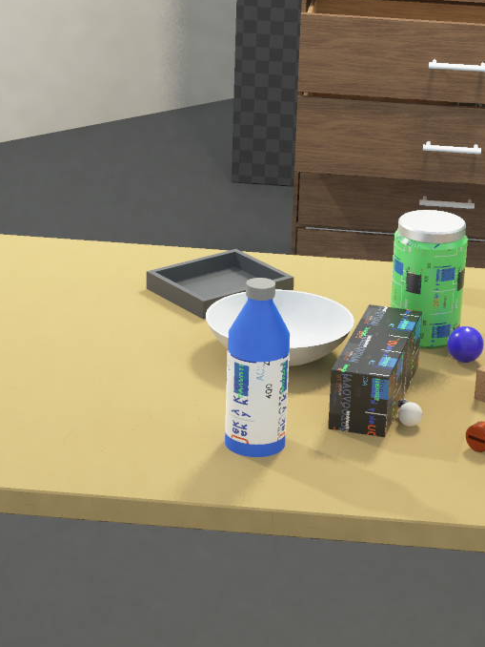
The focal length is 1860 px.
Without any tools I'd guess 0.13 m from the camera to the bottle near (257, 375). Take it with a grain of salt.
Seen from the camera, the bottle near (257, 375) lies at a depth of 1.91 m.
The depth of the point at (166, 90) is 5.77 m.
